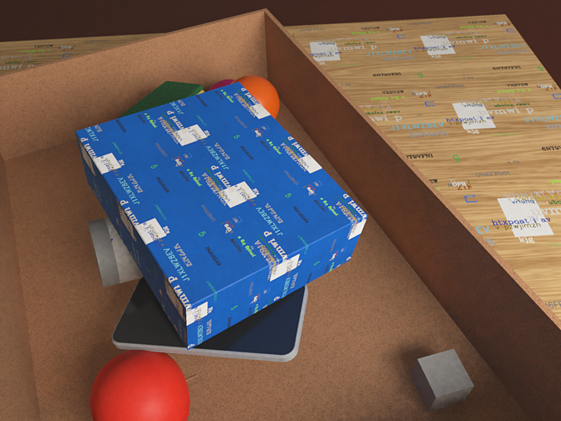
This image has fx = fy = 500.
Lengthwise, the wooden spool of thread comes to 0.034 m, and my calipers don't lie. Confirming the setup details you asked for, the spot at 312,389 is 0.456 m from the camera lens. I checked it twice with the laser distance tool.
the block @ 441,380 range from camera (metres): 0.423
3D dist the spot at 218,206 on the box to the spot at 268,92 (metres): 0.227
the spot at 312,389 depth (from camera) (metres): 0.456
